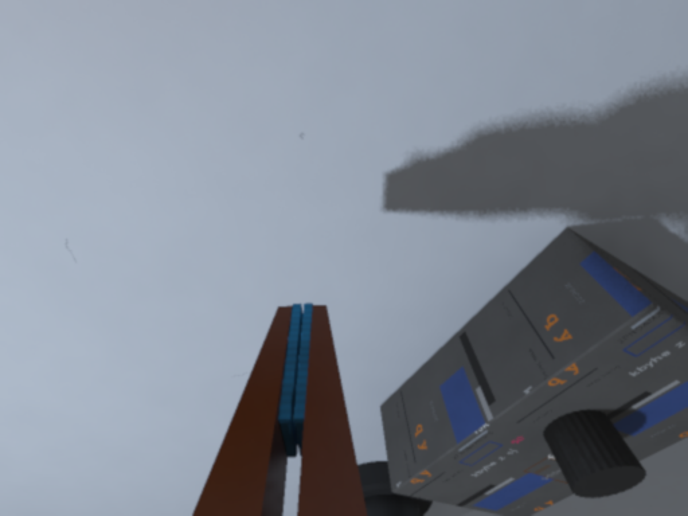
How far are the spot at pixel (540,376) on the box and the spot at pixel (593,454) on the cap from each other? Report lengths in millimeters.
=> Approximately 38 millimetres.
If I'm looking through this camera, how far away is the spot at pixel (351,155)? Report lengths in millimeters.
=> Approximately 146 millimetres.
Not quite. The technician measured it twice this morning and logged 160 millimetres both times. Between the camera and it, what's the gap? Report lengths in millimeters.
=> 160 millimetres.
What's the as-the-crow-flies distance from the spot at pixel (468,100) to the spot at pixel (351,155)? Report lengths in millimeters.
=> Approximately 54 millimetres.
